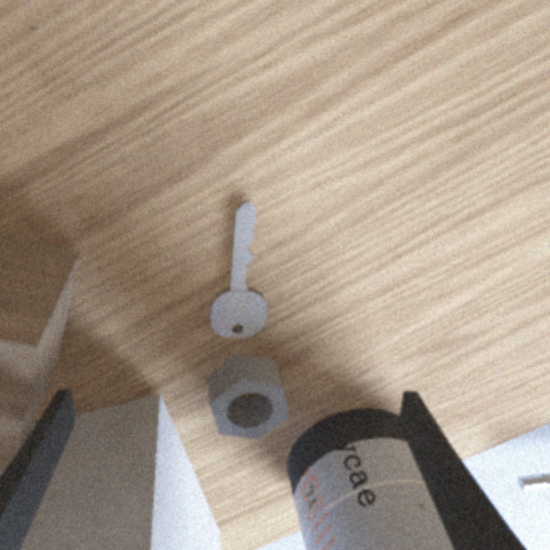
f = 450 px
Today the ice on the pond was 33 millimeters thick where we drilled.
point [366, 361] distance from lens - 178 millimeters.
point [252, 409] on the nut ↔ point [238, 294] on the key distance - 49 millimeters.
